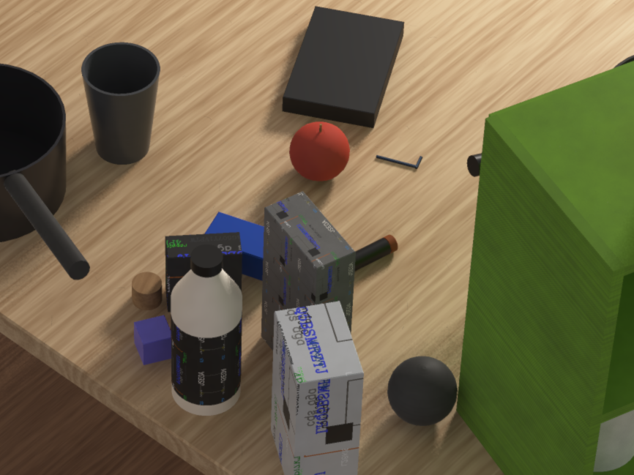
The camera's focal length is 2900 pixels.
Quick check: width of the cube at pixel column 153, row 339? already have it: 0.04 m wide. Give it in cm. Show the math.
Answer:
Physical span ≈ 4.0 cm, as given
Answer: 4.0 cm
